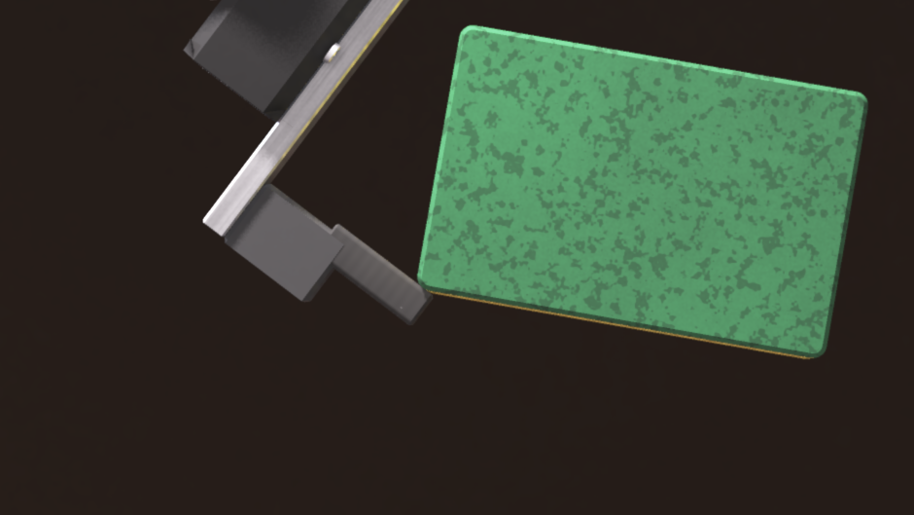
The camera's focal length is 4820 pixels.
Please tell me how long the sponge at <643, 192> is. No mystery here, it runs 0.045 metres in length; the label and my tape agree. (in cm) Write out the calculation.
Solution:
True size = 4.5 cm, as given
Answer: 4.5 cm
